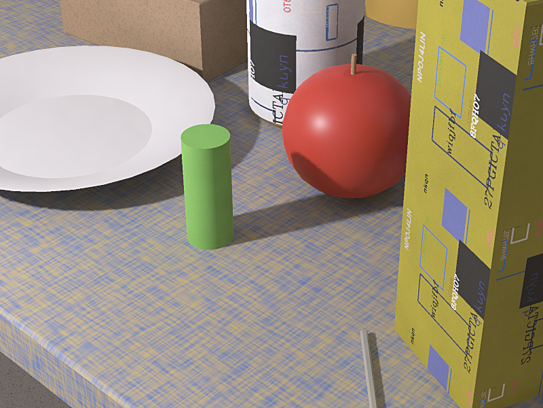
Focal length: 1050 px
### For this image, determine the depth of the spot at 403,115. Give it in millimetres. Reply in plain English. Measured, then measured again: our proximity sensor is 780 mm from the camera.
The depth of the spot at 403,115 is 510 millimeters.

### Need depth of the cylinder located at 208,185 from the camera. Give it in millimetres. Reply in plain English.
The distance from the camera to the cylinder located at 208,185 is 486 millimeters.

